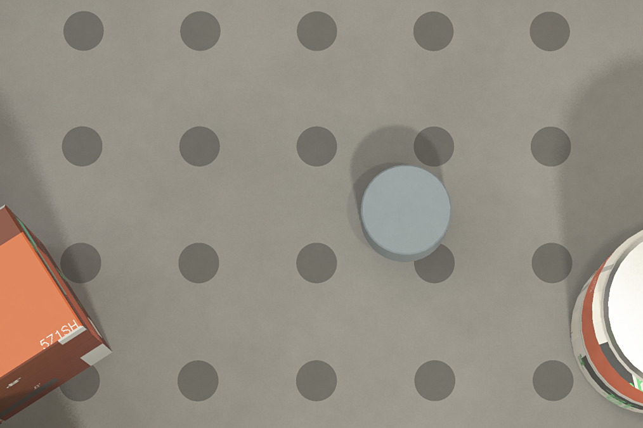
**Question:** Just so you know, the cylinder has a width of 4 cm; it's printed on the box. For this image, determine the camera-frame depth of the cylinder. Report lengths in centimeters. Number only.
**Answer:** 132

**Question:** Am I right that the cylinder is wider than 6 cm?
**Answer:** no

